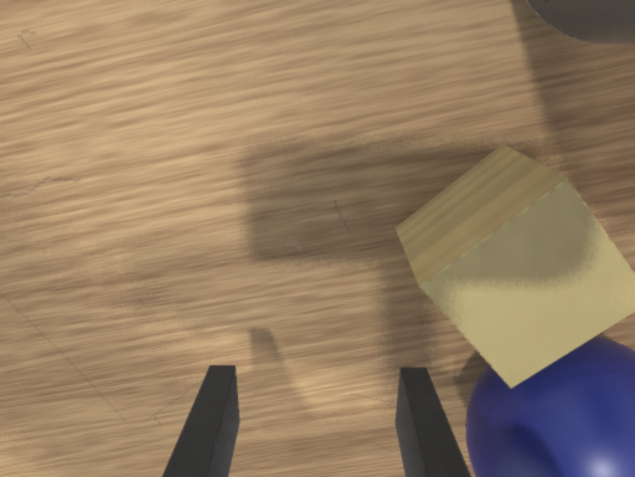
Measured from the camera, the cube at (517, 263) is 8.8cm away.
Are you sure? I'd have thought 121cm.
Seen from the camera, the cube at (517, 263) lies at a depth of 8.8cm.
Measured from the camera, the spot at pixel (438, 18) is 10.2cm away.
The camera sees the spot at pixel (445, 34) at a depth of 10.3cm.
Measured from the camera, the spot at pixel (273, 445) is 14.9cm away.
